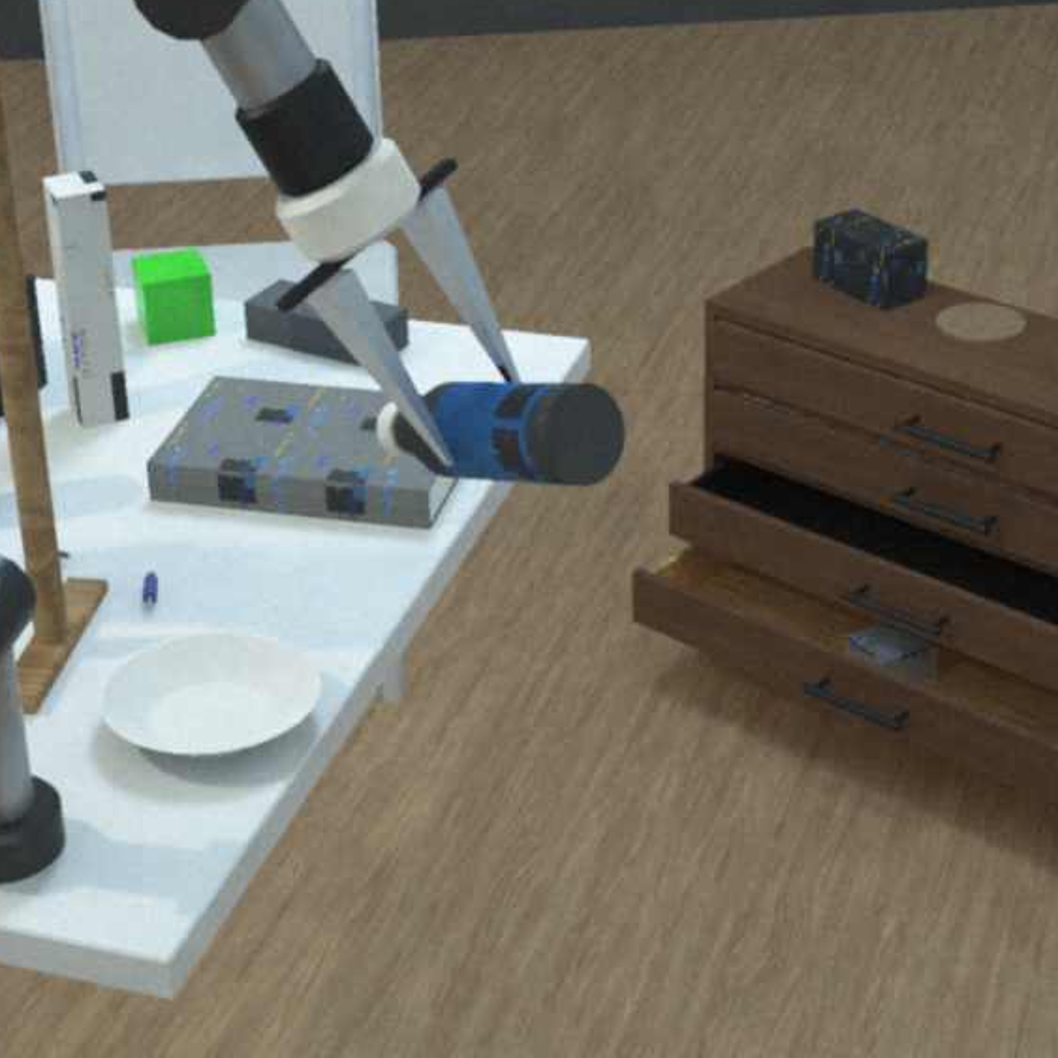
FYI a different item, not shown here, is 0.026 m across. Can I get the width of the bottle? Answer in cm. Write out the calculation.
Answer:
Depth ≈ 131.0 cm
Endpoints: (499, 479), (502, 381)
Span in the image = sqrt((502 - 499)^2 + (479 - 381)^2) = 98 px
Focal length ≈ 2580 px
Physical span = depth * span in the image / focal length = 131.0 * 98 / 2580 = 5.0 cm
